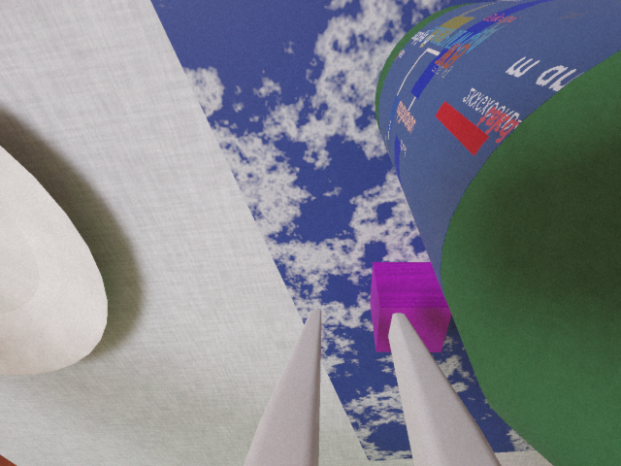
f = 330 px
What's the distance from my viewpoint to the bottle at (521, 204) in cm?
3.6 cm

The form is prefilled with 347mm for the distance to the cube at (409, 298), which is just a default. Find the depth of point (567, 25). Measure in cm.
4.9 cm

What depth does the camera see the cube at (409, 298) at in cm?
16.4 cm

